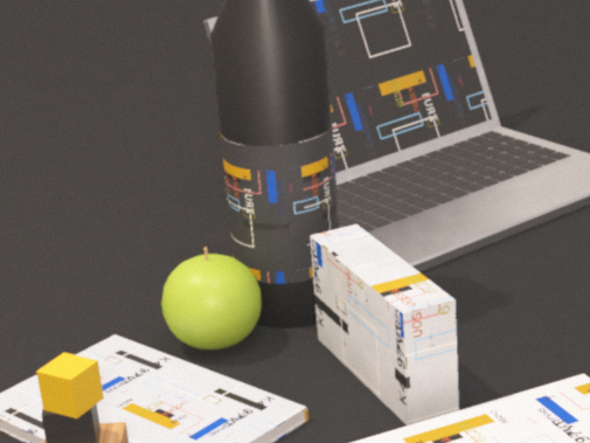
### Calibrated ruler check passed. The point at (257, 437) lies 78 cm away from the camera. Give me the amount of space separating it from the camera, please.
78 cm

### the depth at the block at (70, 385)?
Around 65.1 cm

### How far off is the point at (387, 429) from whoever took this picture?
Around 79.4 cm

